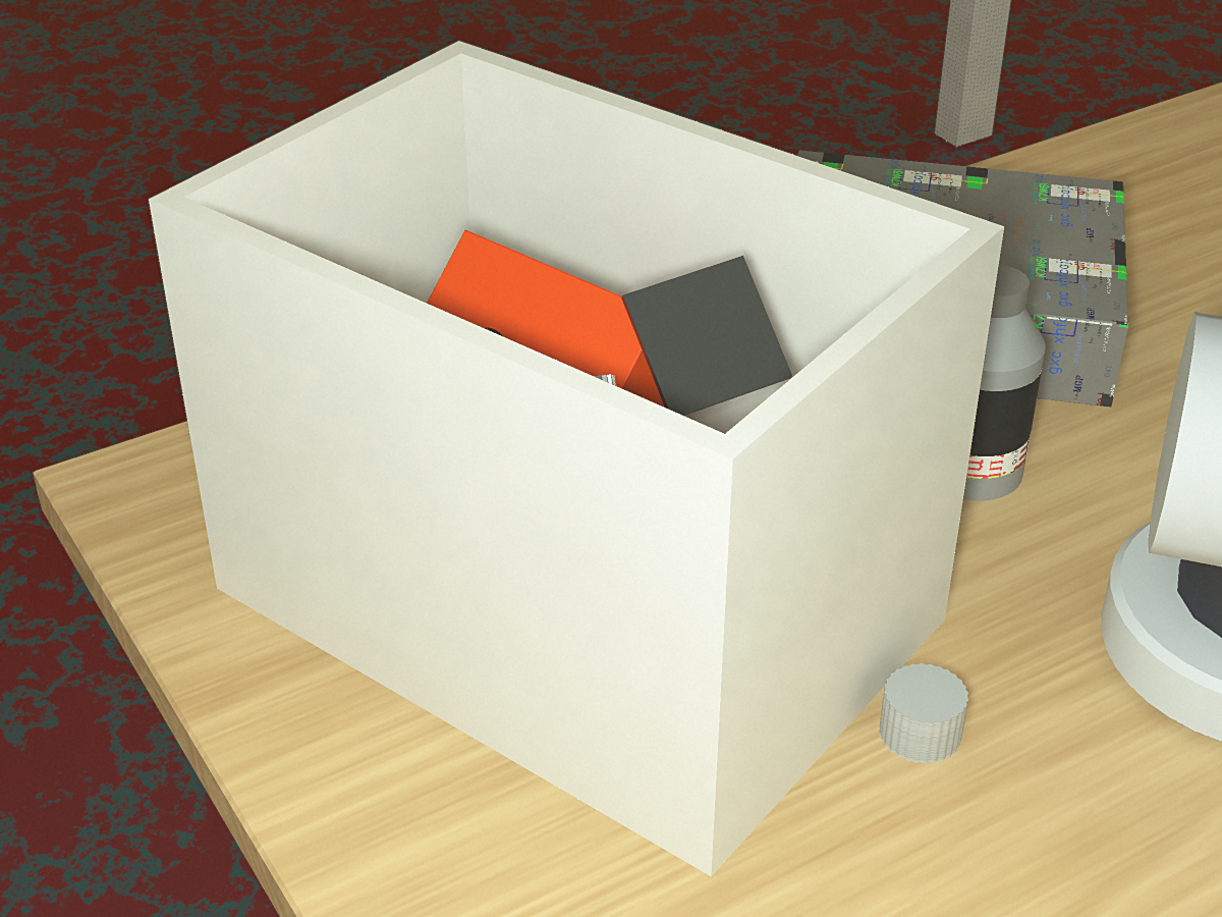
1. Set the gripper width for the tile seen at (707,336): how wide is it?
Around 5.7 centimetres.
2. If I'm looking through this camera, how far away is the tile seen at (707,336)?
Around 76.4 centimetres.
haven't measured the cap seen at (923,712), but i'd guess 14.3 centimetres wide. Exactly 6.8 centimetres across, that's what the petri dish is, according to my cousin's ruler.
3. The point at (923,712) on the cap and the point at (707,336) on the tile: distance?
Around 19.3 centimetres.
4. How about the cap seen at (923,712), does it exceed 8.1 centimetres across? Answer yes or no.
No.
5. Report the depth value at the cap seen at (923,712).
Around 79.8 centimetres.
